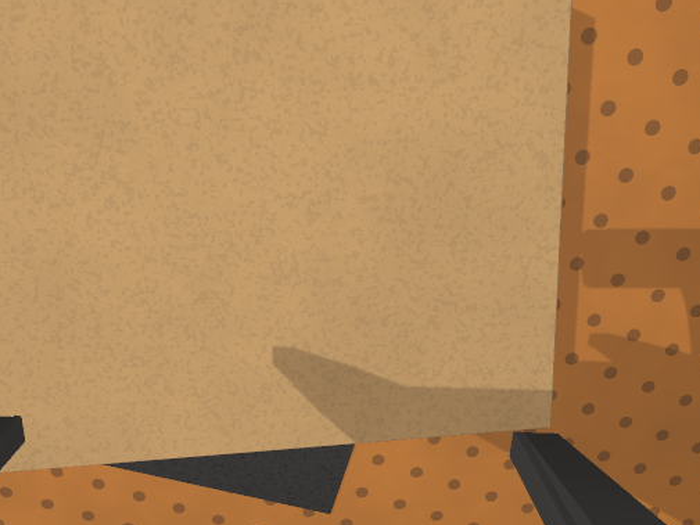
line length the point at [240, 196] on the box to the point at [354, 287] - 6 centimetres
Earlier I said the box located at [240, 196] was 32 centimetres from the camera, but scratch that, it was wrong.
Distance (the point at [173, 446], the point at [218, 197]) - 11 centimetres
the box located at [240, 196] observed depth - 20 centimetres
